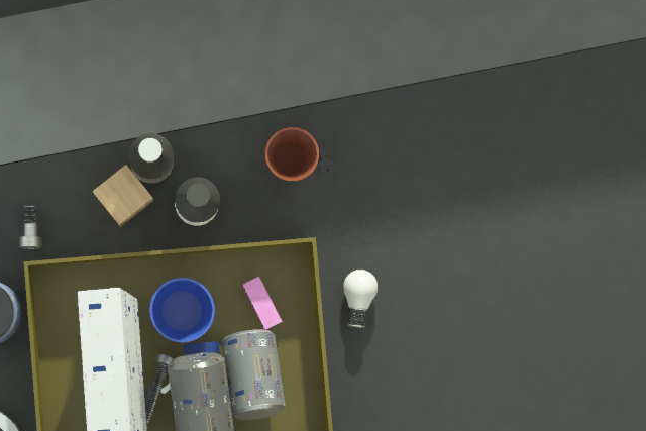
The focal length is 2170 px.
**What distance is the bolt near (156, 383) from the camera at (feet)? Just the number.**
9.8

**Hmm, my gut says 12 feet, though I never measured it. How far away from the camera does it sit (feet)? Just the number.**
9.8

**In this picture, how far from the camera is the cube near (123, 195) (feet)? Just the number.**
9.8

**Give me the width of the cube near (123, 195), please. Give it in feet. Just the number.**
0.2

